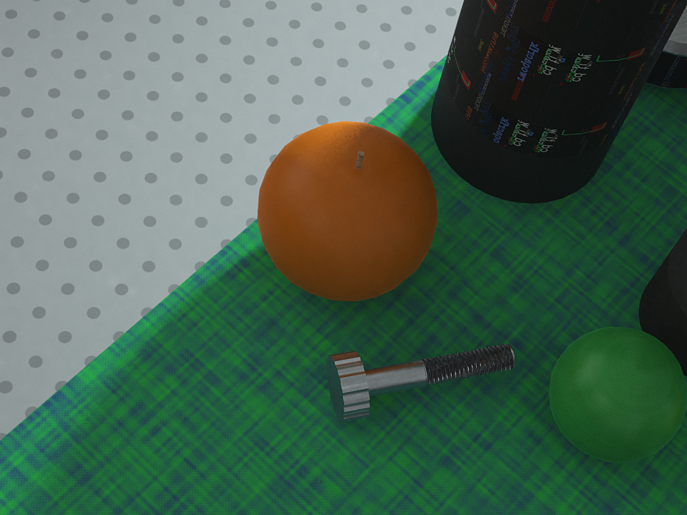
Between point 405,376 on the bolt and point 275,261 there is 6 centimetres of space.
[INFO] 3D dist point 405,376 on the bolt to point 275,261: 6 centimetres
